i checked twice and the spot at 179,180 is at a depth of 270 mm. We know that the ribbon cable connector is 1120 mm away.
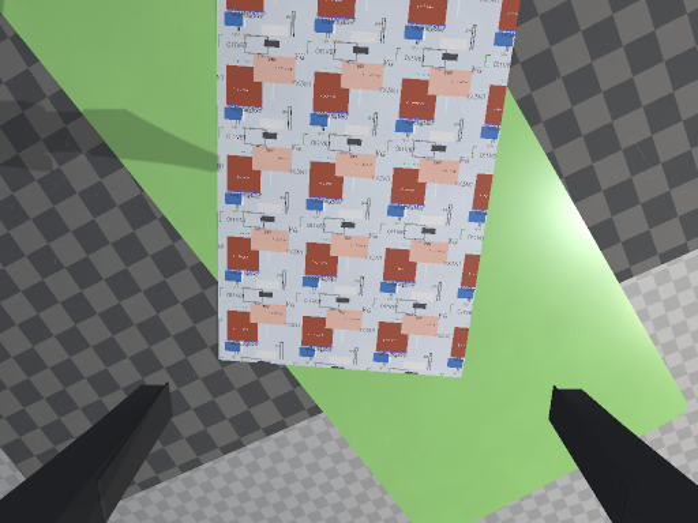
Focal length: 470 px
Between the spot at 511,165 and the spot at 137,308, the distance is 241 mm.
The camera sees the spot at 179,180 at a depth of 270 mm.
